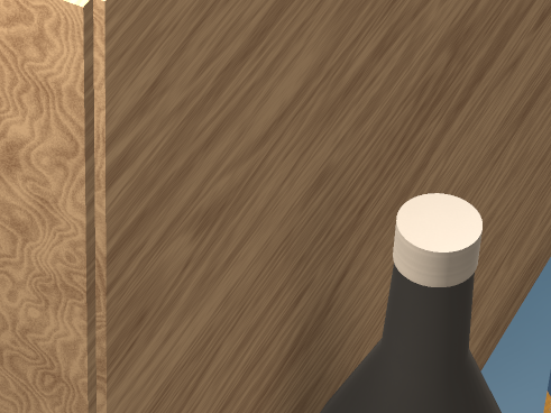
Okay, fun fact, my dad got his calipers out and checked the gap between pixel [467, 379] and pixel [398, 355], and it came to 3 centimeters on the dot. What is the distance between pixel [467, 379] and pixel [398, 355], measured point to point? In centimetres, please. 3 centimeters.
